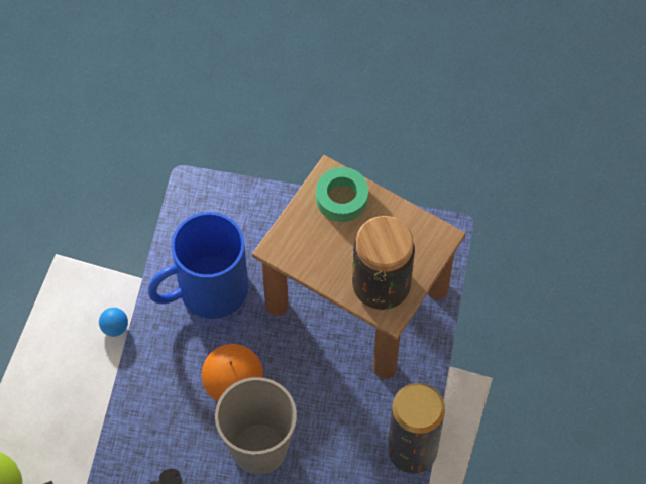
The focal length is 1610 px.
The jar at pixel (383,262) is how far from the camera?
About 156 cm.
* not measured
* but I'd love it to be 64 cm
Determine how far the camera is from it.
About 156 cm.
